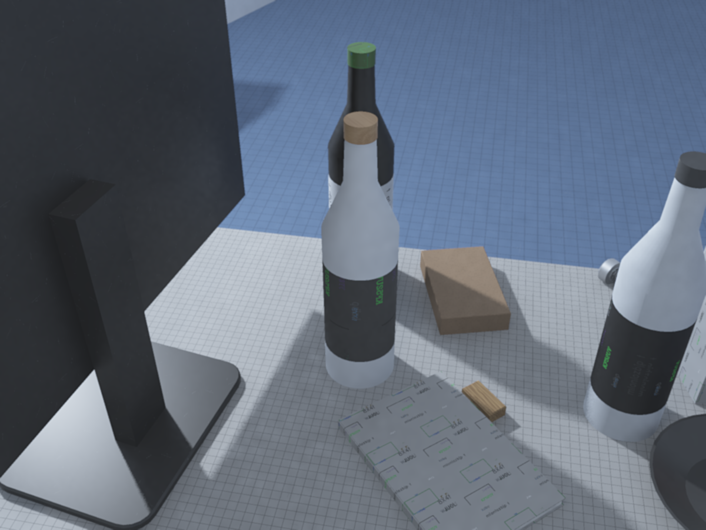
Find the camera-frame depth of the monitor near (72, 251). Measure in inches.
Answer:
24.2
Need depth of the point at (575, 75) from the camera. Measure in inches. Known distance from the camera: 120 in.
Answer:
120
